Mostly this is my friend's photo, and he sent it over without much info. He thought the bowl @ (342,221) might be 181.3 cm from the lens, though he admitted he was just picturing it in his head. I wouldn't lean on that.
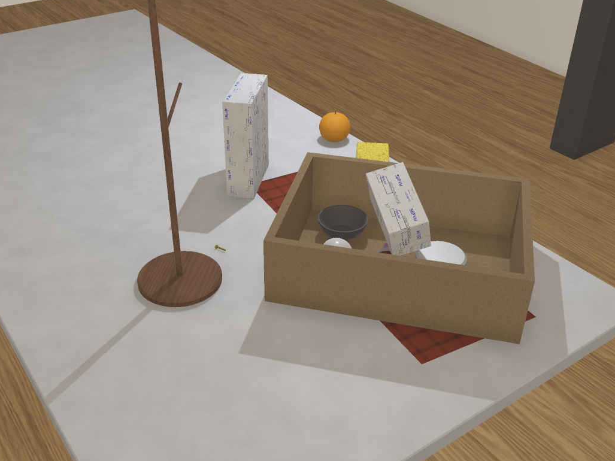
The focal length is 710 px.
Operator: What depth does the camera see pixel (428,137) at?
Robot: 338.1 cm.
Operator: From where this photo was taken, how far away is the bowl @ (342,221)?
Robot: 134.4 cm.
